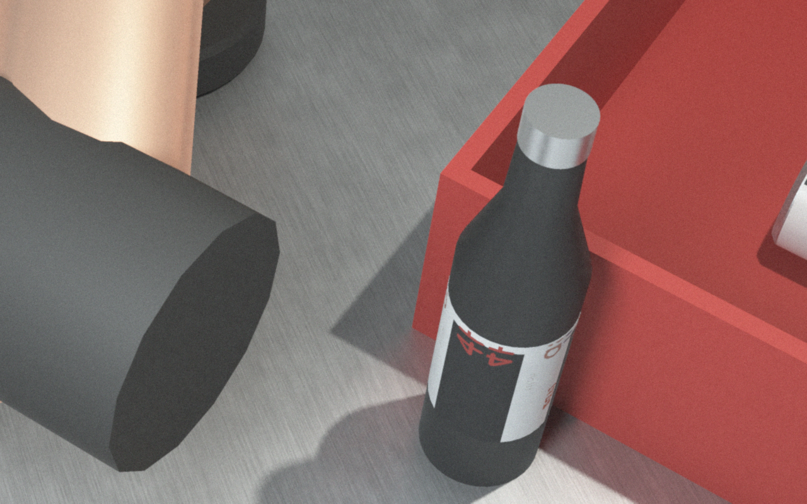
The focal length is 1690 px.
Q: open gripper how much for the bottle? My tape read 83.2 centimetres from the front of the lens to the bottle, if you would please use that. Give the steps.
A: Depth ≈ 83.2 cm (from the question)
Opposite edges: (452, 265), (582, 304)
Apparent size = √((582 - 452)² + (304 - 265)²) = 136 px
Actual size = depth · apparent size / focal length = 83.2 · 136 / 1690 = 6.7 cm
